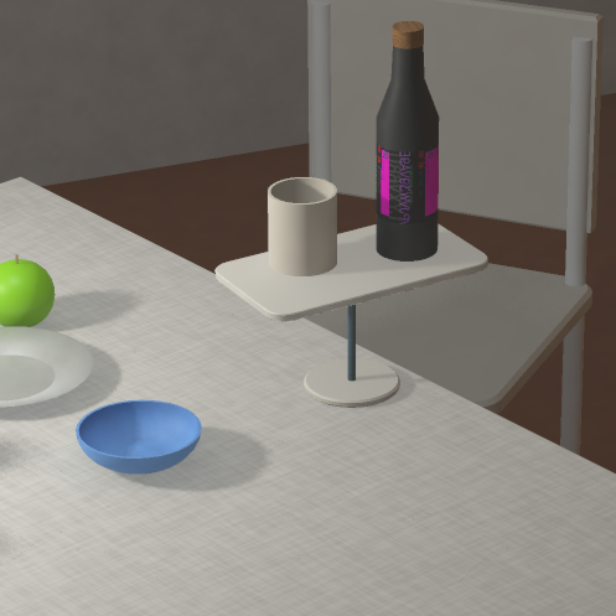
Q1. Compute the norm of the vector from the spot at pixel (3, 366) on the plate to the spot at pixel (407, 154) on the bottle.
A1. 47 cm.

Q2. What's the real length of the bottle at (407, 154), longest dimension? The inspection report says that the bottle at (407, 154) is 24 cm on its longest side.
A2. 24 cm.

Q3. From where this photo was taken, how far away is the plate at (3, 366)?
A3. 332 cm.

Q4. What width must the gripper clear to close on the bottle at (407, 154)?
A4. 6 cm.

